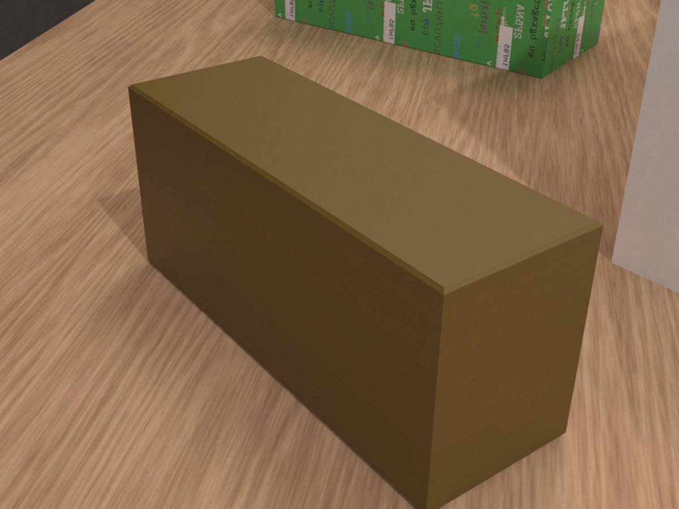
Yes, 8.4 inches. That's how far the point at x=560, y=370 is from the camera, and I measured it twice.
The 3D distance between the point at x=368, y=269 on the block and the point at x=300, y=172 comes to 1.5 inches.
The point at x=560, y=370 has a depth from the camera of 8.4 inches.
